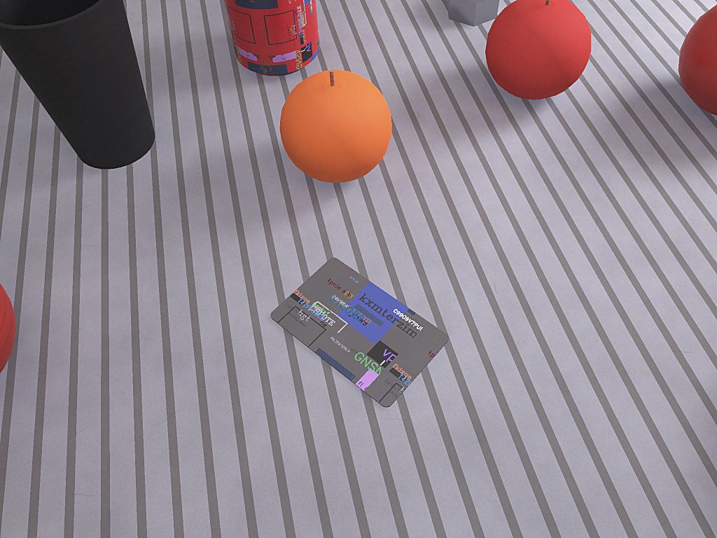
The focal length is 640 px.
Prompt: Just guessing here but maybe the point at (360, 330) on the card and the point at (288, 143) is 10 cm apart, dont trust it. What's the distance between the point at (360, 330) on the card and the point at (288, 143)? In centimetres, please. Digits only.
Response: 12.2

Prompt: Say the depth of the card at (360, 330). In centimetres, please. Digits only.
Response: 34.7

